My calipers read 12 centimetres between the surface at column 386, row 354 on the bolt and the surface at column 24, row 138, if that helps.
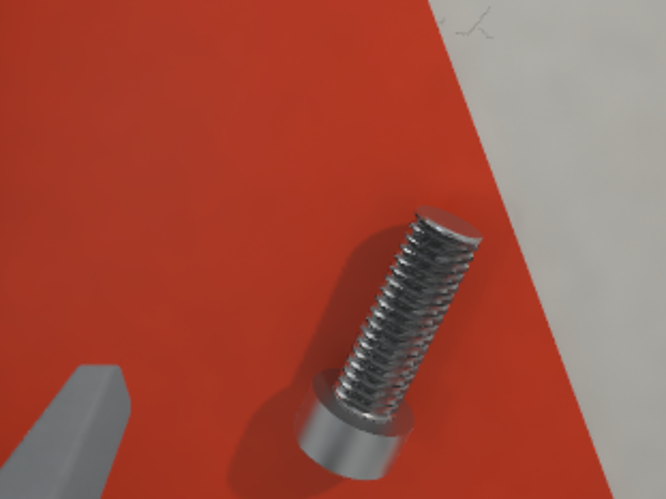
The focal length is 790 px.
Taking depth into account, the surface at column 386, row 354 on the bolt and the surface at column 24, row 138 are 12 centimetres apart.
